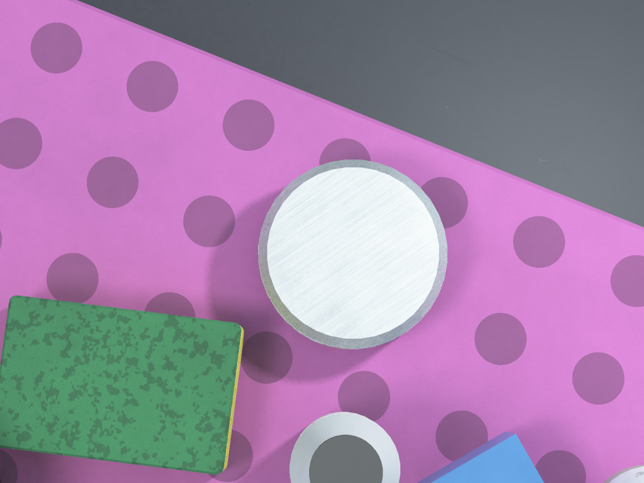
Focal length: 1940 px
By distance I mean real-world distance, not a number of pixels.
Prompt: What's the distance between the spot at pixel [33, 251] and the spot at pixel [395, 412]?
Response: 184 mm

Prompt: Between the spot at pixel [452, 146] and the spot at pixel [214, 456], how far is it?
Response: 880 mm

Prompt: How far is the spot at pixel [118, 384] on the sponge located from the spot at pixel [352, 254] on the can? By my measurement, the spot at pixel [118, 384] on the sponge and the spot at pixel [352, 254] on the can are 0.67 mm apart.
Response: Roughly 119 mm. The 0.67 mm figure must have the wrong number or unit.

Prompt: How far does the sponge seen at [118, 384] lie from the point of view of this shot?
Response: 860 mm

